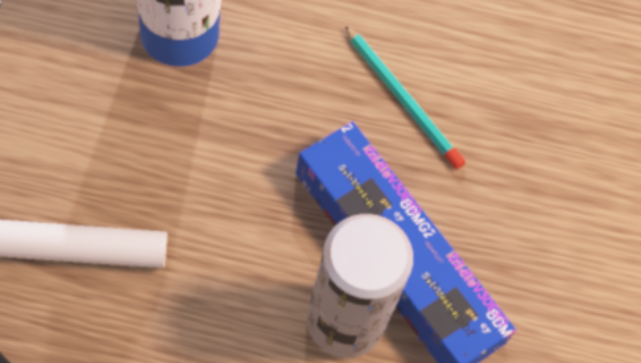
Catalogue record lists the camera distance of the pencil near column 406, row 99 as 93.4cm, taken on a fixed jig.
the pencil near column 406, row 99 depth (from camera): 93.4cm.
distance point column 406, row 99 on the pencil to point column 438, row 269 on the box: 14.4cm.
